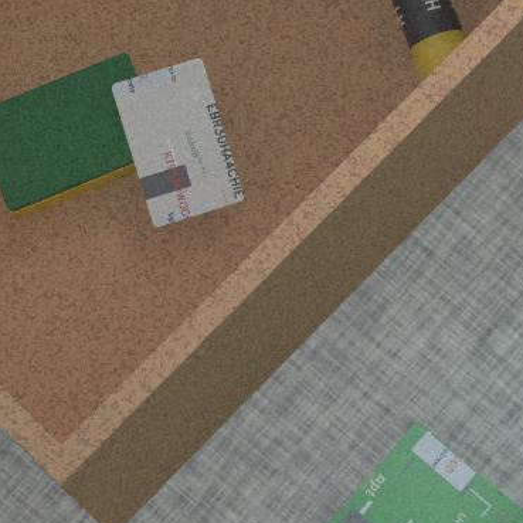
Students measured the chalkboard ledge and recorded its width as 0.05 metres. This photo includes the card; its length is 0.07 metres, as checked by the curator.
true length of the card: 0.07 metres
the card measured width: 0.04 metres
